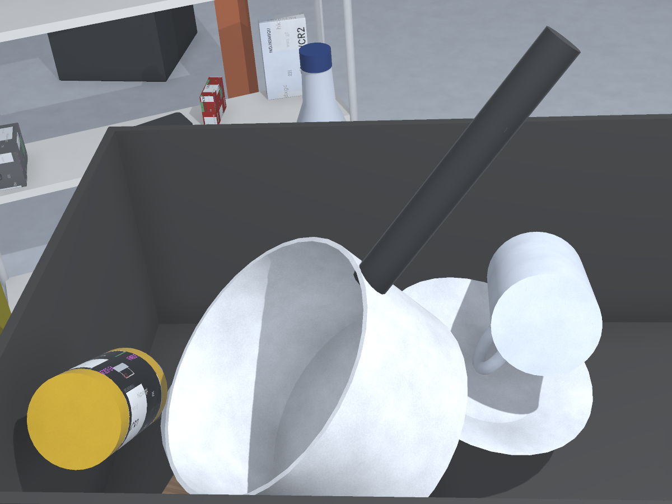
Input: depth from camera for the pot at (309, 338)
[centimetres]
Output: Approximately 67.9 centimetres.
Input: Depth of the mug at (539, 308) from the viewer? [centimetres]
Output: Approximately 68.2 centimetres.
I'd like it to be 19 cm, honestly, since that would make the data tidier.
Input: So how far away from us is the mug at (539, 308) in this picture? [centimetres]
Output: Approximately 68.2 centimetres.
